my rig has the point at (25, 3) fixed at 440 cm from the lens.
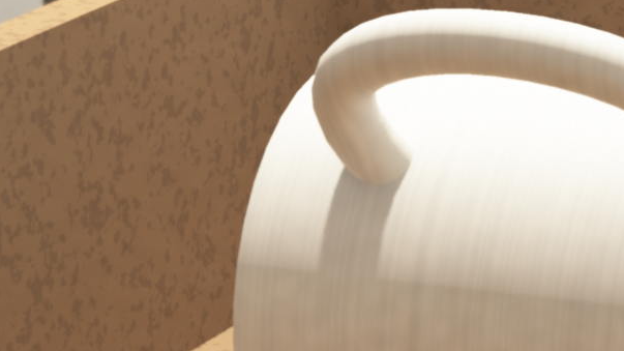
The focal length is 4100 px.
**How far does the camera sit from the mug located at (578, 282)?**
62 cm

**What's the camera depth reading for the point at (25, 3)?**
440 cm

